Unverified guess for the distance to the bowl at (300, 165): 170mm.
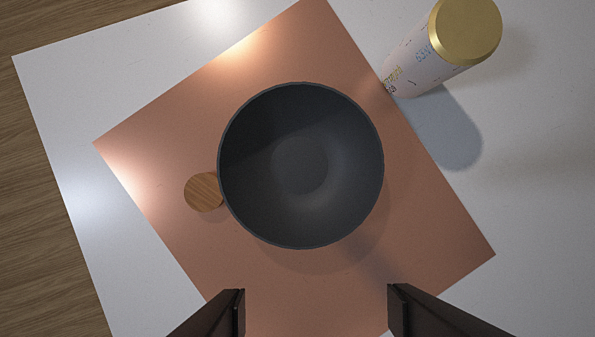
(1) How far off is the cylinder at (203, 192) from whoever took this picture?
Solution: Maybe 314mm.
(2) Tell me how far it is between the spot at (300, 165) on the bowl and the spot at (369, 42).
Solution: Close to 187mm.
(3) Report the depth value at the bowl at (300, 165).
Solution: Looks like 334mm.
